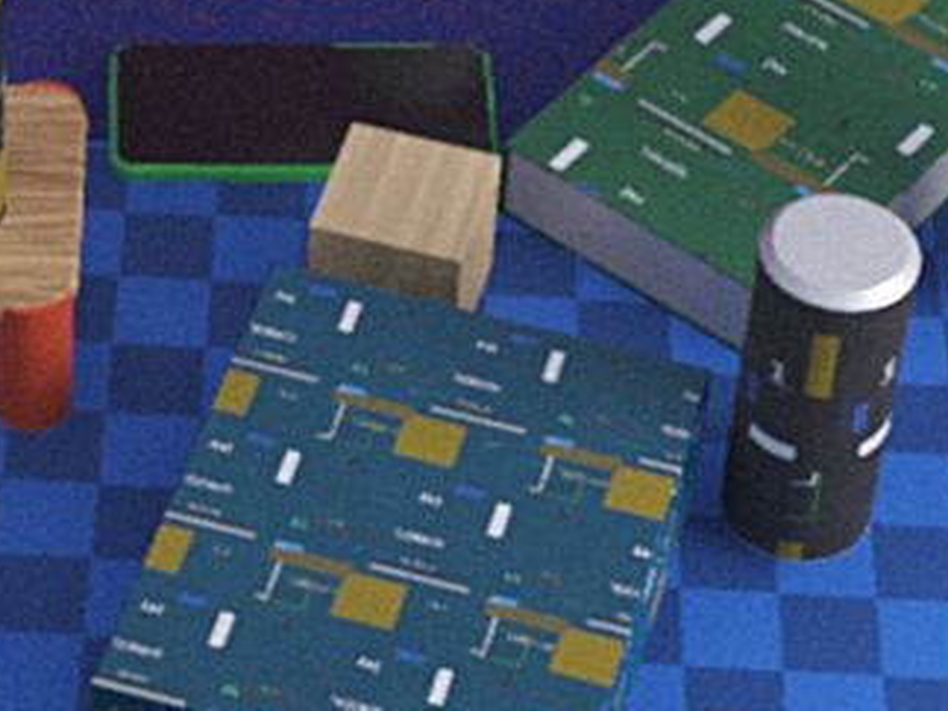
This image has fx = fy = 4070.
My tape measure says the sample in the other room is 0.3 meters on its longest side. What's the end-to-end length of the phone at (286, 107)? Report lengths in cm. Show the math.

Depth ≈ 155.8 cm
Edges: (112, 113), (491, 113)
Size in pixels = 491 − 112 = 379 px
True size = depth × size in pixels / focal length = 155.8 × 379 / 4070 = 14.5 cm
